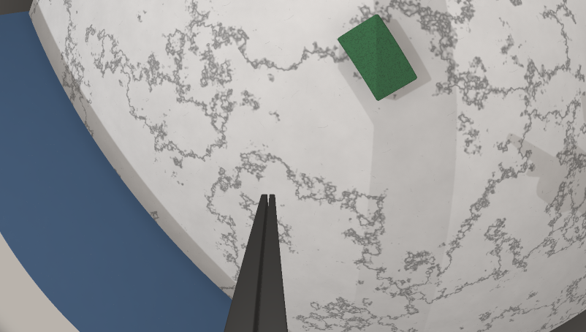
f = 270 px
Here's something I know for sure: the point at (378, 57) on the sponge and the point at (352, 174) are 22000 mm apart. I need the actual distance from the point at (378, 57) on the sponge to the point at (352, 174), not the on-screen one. About 181 mm, going by the photo. Is 22000 mm a typo?
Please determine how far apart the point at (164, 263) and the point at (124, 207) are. 157 mm
